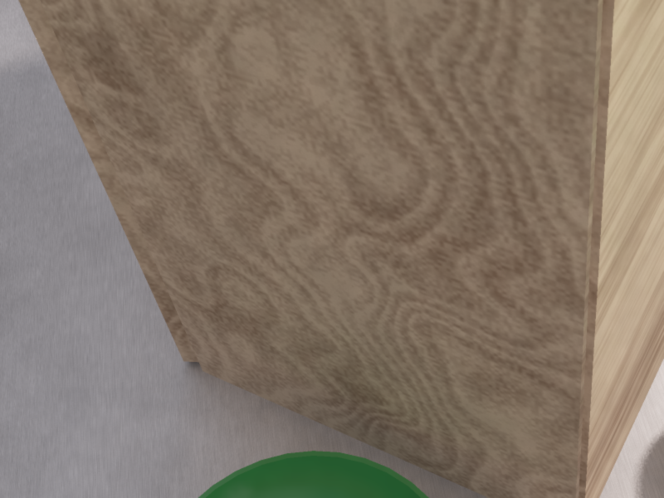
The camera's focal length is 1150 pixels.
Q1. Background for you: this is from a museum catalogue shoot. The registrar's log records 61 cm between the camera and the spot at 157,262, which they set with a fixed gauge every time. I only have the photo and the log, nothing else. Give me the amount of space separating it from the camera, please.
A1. 61 cm.

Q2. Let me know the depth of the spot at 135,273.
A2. 75.1 cm.

